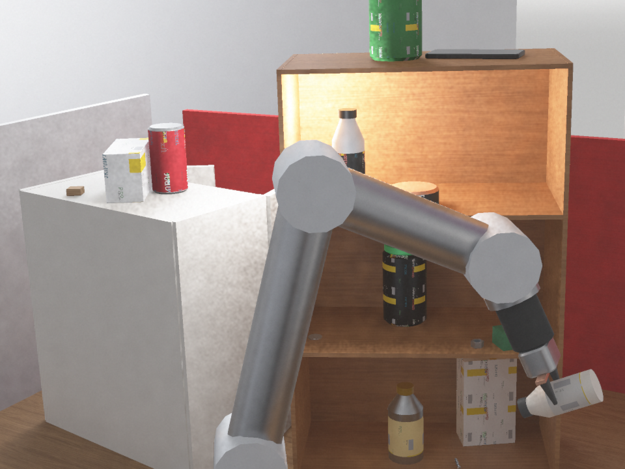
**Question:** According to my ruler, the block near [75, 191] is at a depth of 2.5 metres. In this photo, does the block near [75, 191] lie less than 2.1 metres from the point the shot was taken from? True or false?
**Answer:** false

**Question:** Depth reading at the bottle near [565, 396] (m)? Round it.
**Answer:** 2 metres

